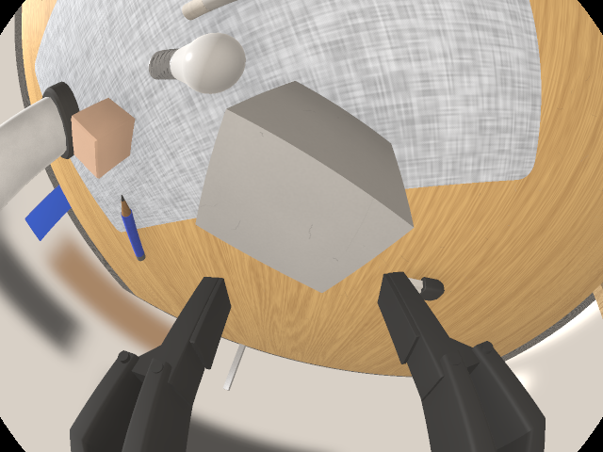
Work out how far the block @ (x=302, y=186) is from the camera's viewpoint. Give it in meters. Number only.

0.054

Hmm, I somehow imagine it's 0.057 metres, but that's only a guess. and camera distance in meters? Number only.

0.054

